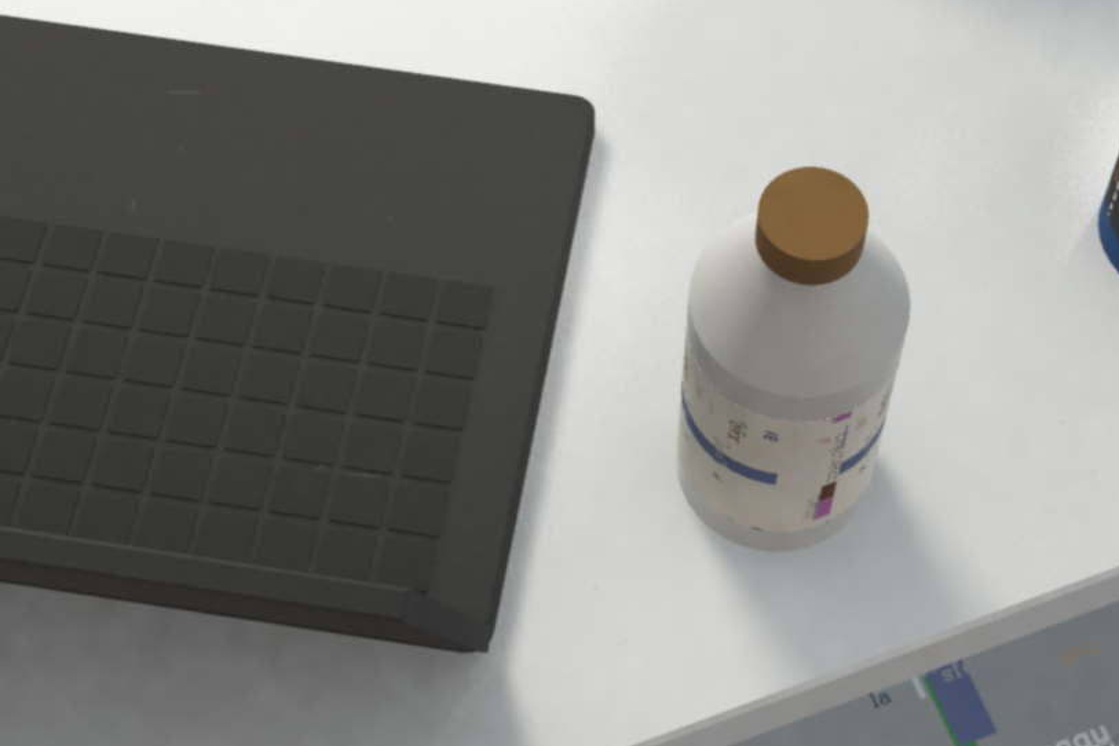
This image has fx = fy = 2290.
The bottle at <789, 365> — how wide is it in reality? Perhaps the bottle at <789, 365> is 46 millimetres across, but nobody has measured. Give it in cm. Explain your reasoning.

Distance from the camera: about 65.4 cm
Endpoints: (686, 334), (894, 383)
Size in the image = sqrt((894 - 686)^2 + (383 - 334)^2) = 214 px
Real size = distance from the camera * size in the image / focal length = 65.4 * 214 / 2290 = 6.1 cm
